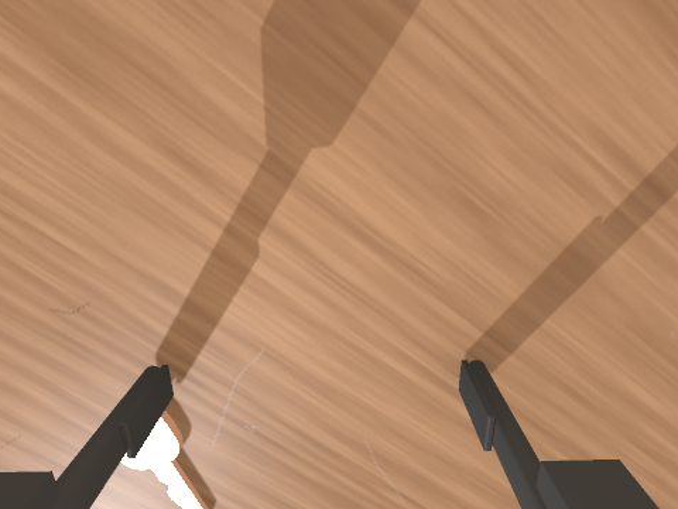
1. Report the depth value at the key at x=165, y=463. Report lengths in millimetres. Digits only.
130
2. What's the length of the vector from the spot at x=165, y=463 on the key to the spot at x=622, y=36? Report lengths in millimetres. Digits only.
176
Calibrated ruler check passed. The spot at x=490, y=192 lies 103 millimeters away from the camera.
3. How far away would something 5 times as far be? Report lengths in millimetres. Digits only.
515
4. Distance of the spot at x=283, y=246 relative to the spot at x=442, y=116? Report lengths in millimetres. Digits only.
54
